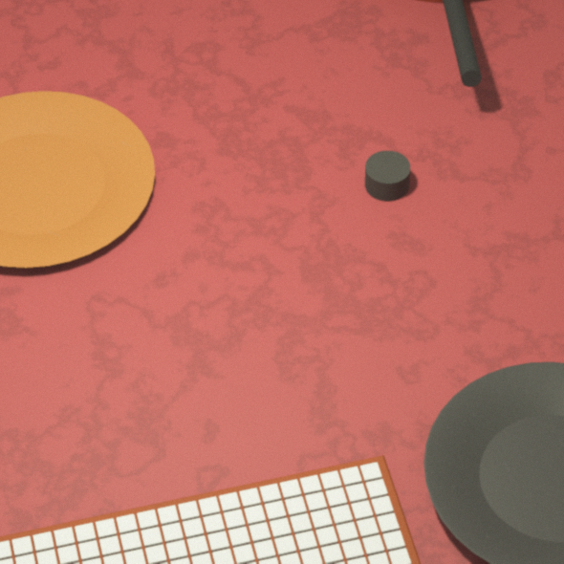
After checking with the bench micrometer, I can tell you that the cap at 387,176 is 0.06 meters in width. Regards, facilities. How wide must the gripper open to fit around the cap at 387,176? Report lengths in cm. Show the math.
Actual span ~ 6.0 cm (as stated)
No estimate is needed, so the answer is 6.0 cm.
